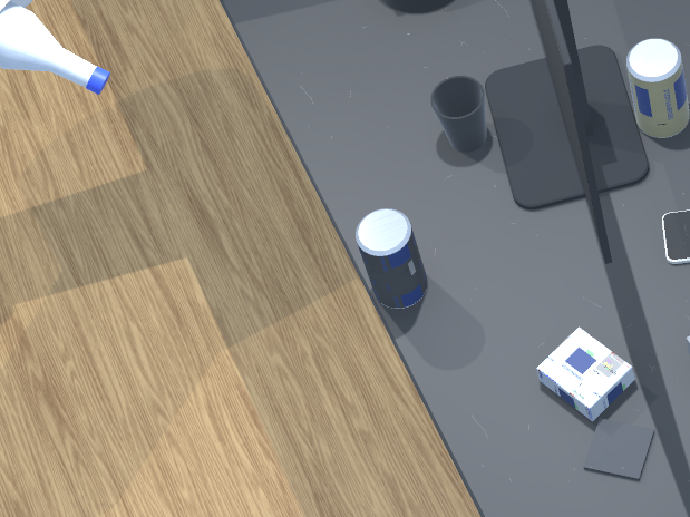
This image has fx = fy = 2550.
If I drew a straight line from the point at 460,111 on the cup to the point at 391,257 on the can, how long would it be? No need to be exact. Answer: About 0.3 m.
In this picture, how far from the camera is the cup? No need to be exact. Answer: About 3.2 m.
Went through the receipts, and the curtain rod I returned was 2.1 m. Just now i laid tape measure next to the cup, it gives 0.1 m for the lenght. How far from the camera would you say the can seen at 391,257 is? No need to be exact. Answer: About 3.2 m.
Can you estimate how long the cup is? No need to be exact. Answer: 0.1 m.
